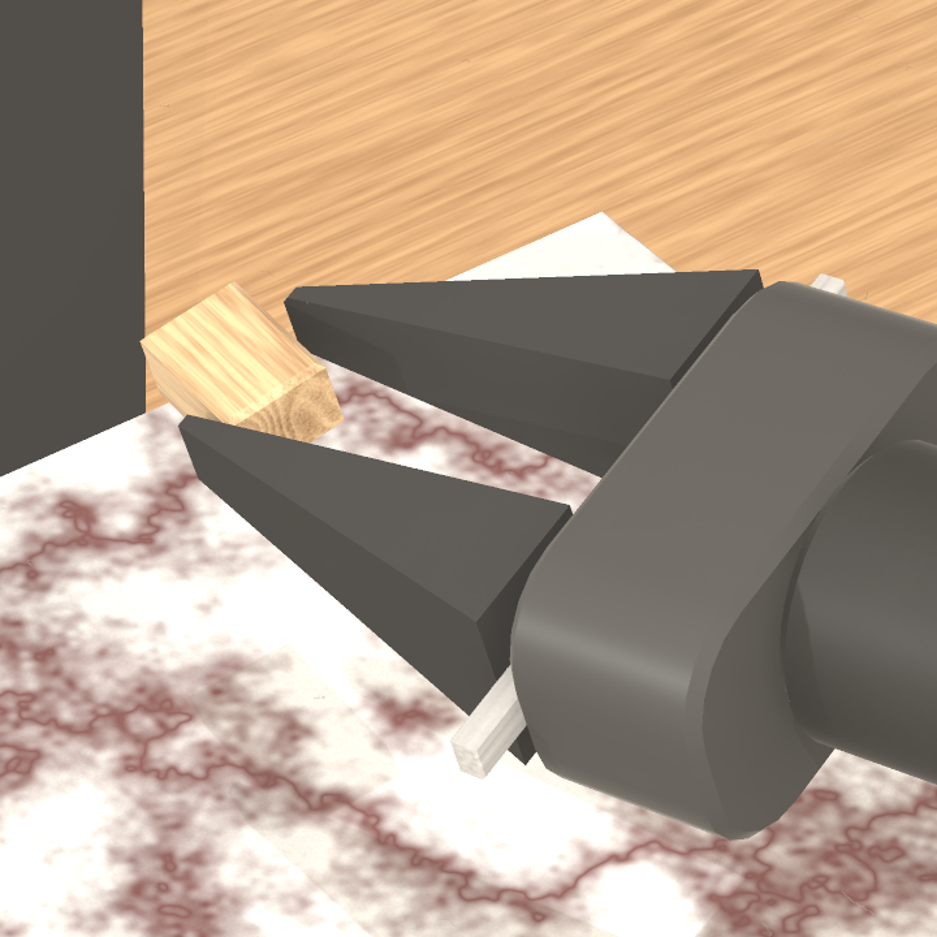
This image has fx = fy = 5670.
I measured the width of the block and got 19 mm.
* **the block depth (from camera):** 869 mm
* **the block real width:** 19 mm
